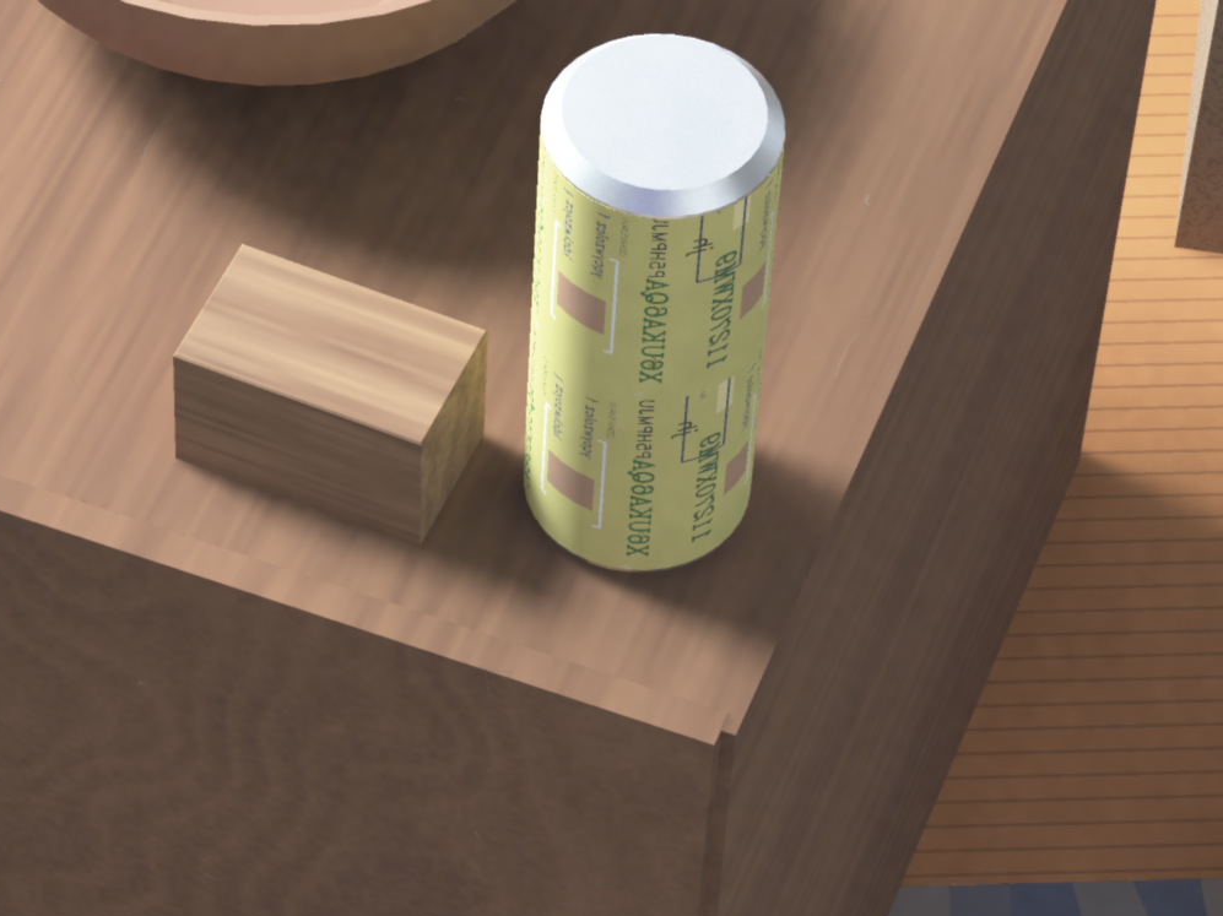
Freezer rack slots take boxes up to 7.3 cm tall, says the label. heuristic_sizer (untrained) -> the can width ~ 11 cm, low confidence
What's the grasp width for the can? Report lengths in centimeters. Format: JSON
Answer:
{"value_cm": 5}
